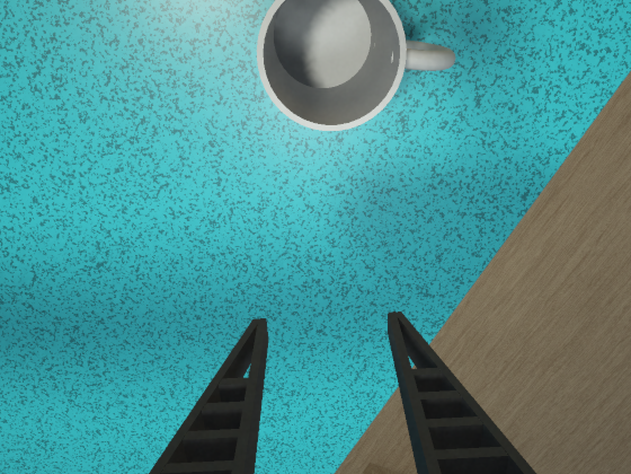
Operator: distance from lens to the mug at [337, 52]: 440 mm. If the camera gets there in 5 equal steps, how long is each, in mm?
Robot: 88 mm.
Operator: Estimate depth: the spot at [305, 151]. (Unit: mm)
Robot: Approximately 482 mm.
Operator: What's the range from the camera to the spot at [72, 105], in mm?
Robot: Approximately 458 mm.
